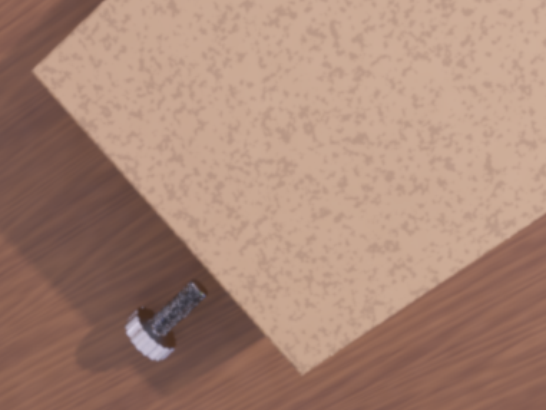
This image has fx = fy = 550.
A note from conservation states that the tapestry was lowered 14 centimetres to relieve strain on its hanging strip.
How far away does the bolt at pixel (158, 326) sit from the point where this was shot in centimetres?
About 18.3 cm
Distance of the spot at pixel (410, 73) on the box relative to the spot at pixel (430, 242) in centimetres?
About 4.7 cm
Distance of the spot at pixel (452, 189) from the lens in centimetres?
About 15.7 cm
